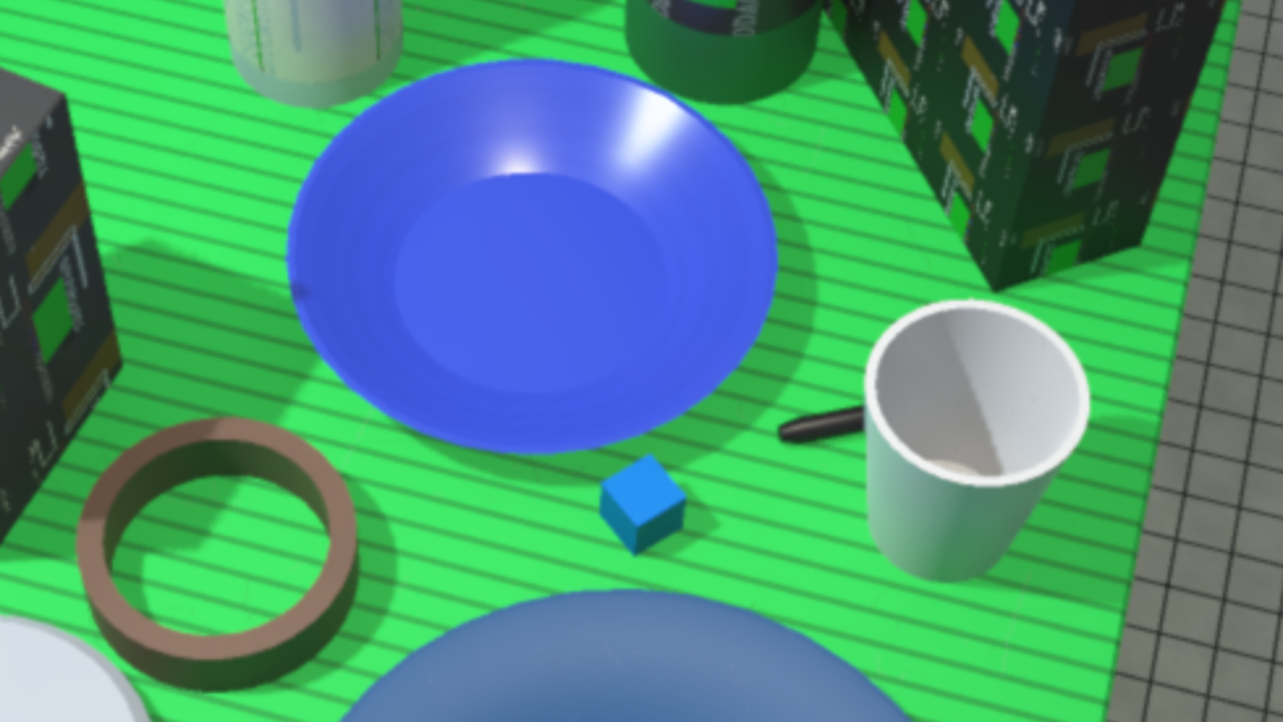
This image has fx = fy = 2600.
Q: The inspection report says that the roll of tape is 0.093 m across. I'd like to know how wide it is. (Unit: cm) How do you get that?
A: True size = 9.3 cm (from the question)
Answer: 9.3 cm
